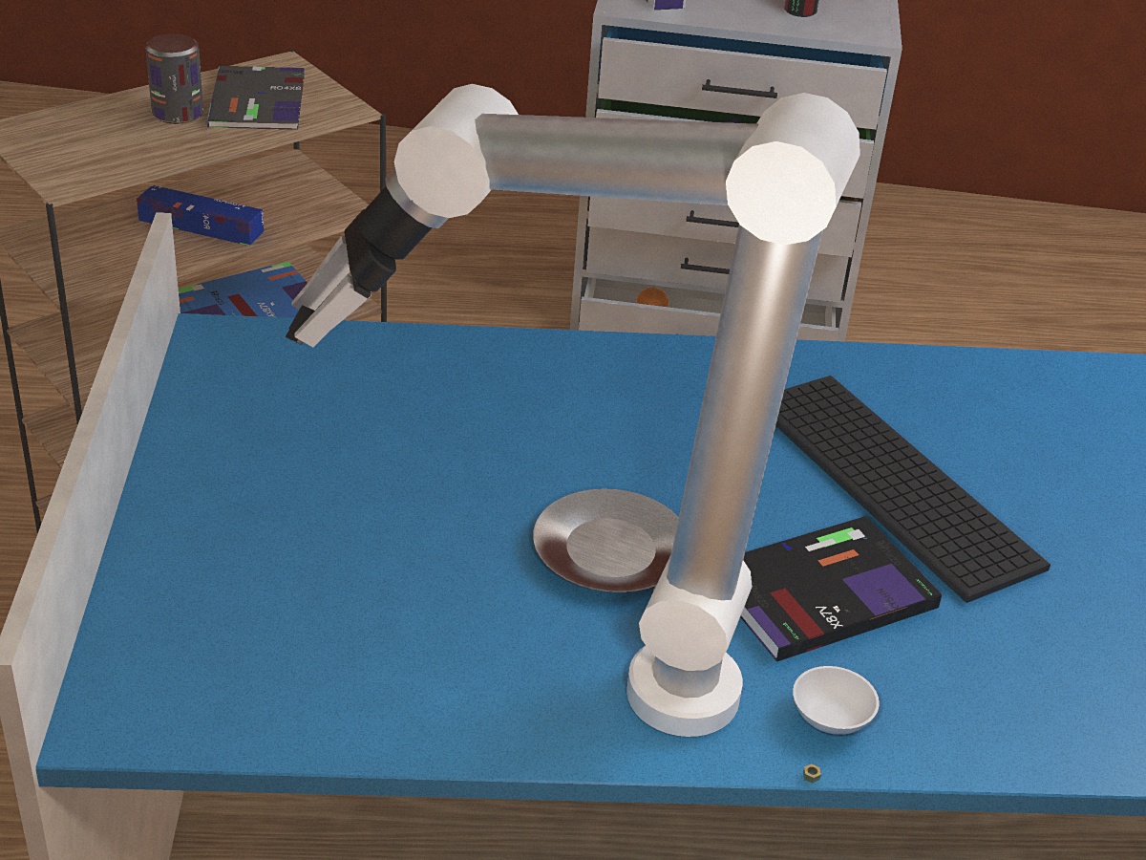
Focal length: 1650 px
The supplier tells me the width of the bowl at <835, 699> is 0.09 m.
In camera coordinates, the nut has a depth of 1.68 m.
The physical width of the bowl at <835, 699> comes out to 0.09 m.
